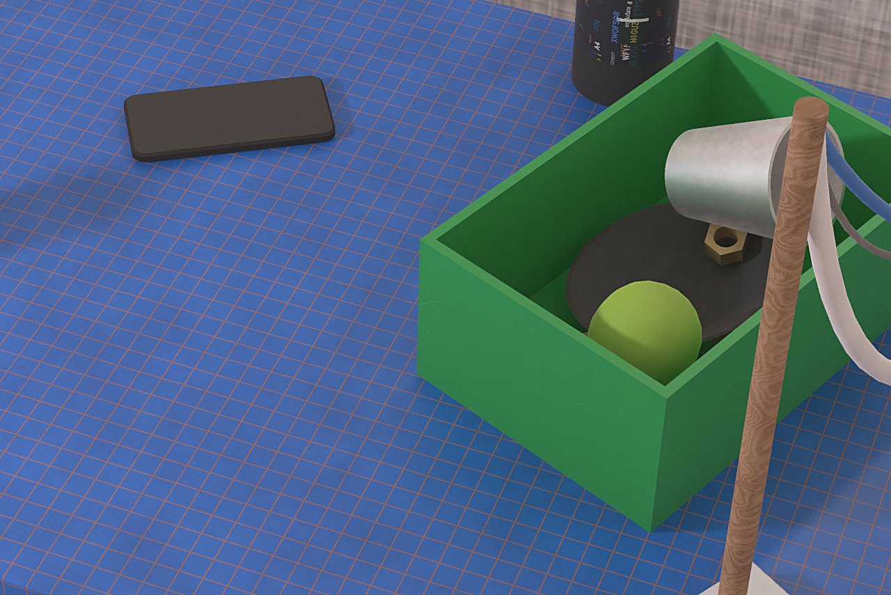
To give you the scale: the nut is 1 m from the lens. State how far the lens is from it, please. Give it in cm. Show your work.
Distance ≈ 100.0 cm (given)
No estimate is needed, so the answer is 100.0 cm.
